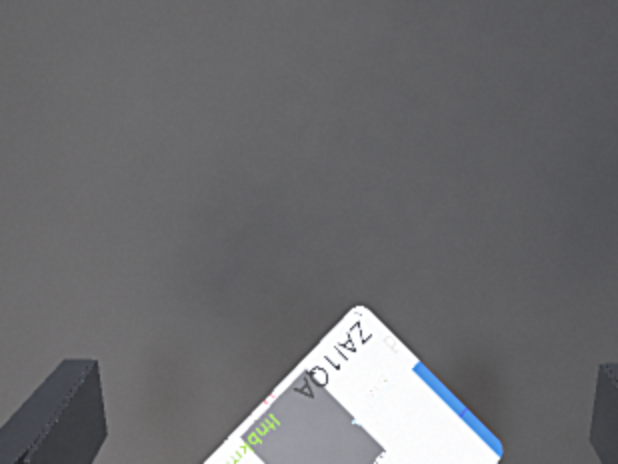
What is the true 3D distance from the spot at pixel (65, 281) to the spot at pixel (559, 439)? 13.9 cm.
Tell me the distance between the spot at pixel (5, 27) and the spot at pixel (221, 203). 8.5 cm.
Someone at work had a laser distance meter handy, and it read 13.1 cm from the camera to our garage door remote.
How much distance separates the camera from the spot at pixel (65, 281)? 17.2 cm.
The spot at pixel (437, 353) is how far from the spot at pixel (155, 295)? 7.8 cm.
